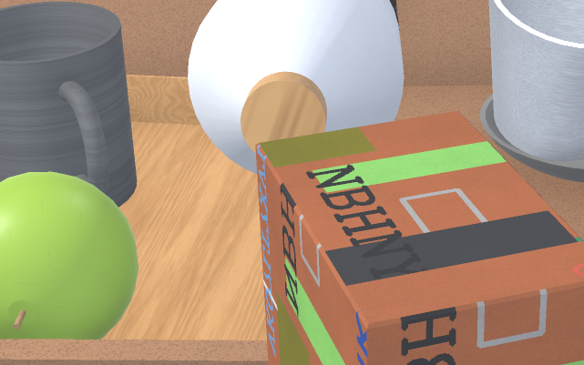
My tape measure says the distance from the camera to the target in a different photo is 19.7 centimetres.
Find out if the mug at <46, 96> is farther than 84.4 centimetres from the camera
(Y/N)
N

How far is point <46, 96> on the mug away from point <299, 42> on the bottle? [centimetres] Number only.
18.7

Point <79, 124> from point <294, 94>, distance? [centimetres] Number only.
18.7

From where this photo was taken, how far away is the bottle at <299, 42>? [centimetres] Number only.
50.7

